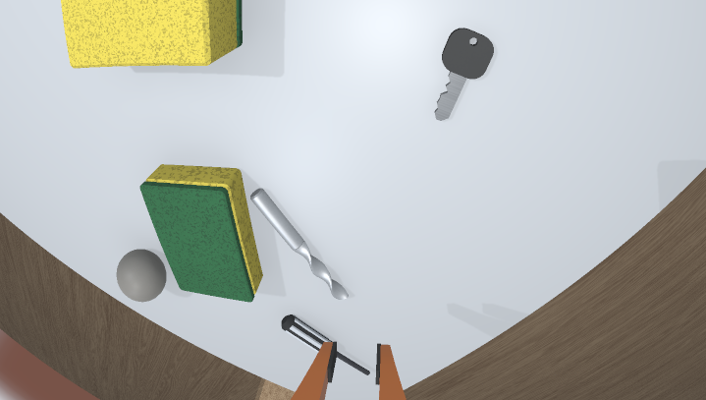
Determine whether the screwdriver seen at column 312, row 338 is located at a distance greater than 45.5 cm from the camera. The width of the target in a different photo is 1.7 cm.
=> nope
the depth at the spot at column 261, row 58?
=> The camera is 18.4 cm from the spot at column 261, row 58.
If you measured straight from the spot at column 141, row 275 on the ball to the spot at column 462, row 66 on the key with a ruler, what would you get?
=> That's roughly 25.9 cm.
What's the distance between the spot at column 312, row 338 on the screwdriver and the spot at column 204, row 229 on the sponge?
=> 13.6 cm
